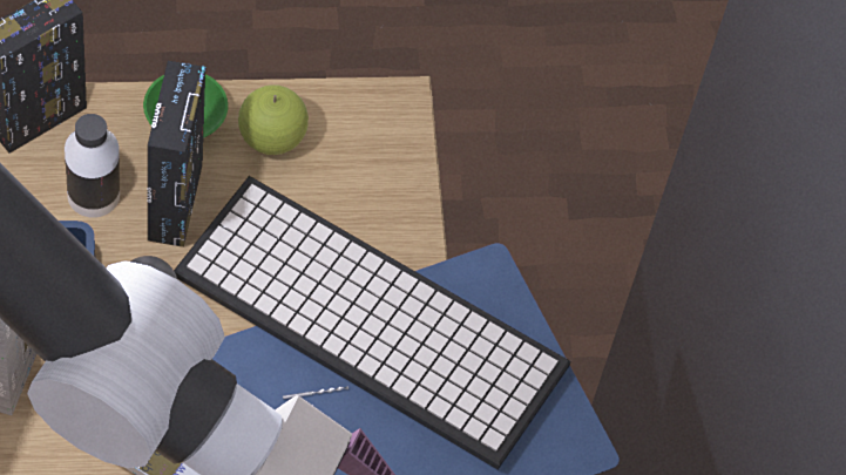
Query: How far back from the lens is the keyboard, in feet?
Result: 7.6 ft
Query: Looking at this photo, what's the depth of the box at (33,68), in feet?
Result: 7.7 ft
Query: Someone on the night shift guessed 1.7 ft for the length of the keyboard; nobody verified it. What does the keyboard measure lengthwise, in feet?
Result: 1.2 ft
